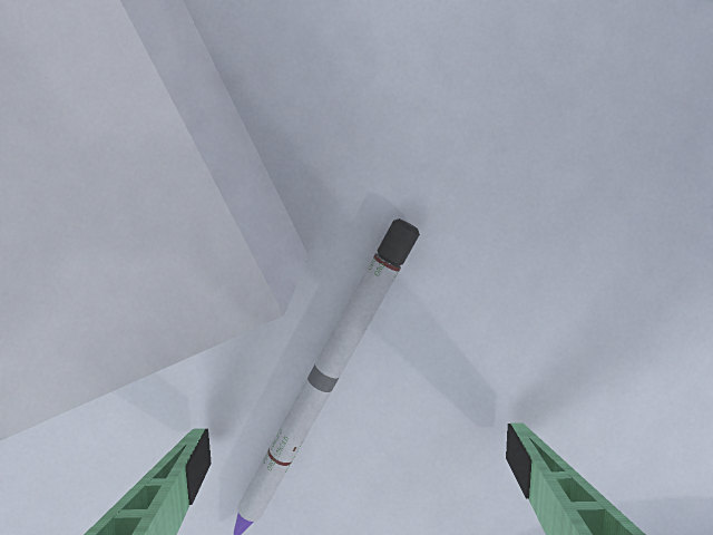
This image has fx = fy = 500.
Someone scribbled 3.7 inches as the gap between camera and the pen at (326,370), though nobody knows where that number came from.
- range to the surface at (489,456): 5.6 inches.
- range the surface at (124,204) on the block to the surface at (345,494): 4.1 inches.
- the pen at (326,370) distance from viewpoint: 5 inches.
